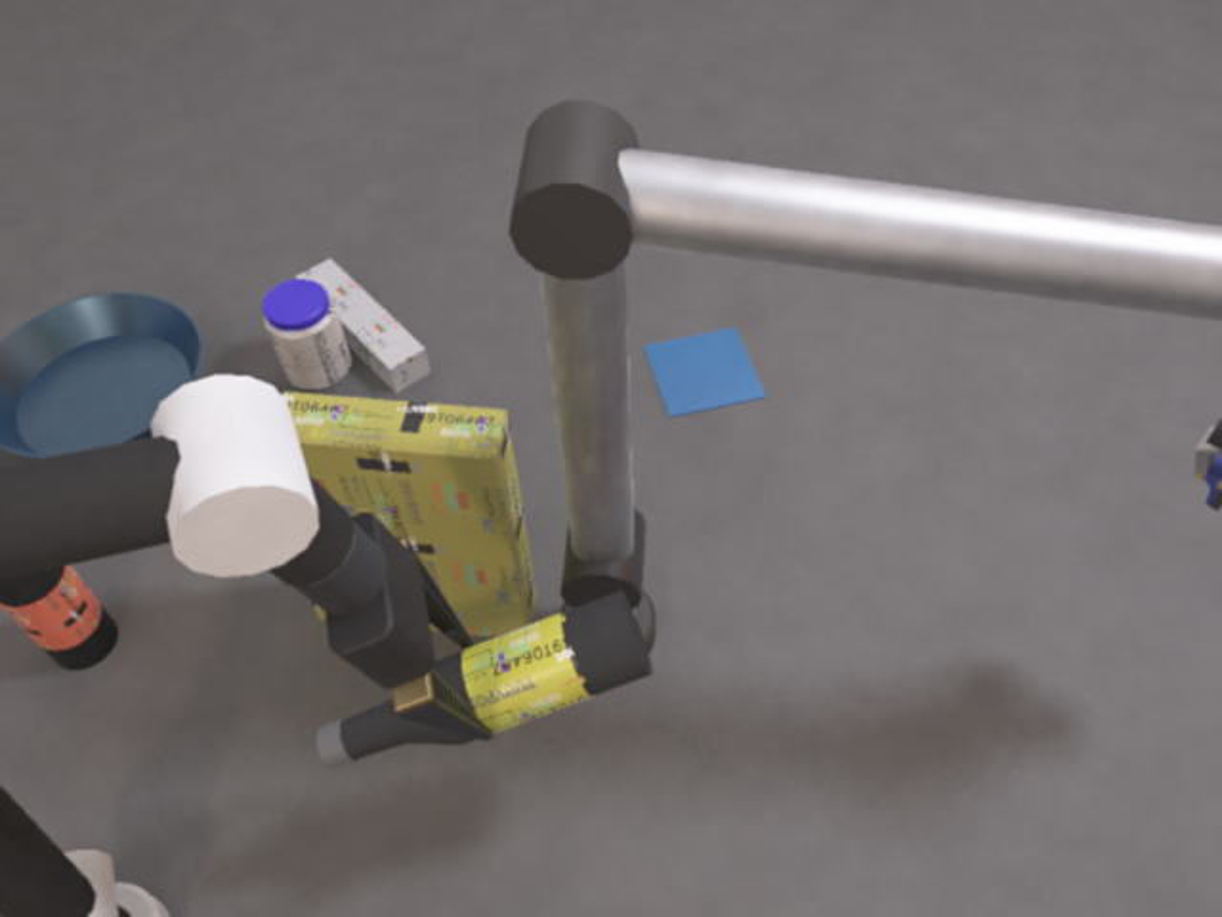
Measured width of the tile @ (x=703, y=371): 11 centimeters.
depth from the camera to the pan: ~124.3 centimeters
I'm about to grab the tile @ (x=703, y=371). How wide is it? 11 centimeters
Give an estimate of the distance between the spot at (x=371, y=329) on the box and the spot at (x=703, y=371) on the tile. ~38.7 centimeters
